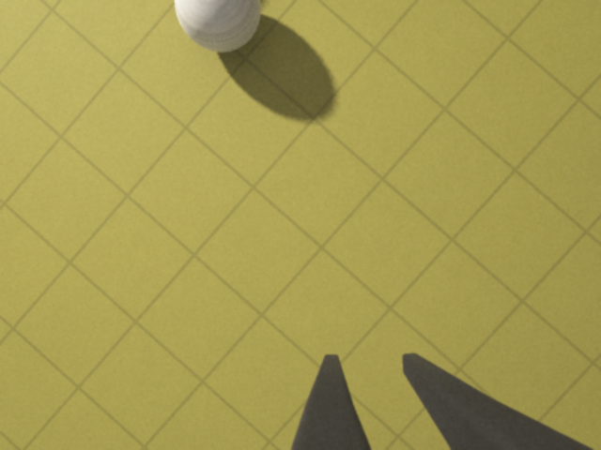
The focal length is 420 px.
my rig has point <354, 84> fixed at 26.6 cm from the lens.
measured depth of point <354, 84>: 26.6 cm
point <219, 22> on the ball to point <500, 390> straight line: 27.9 cm
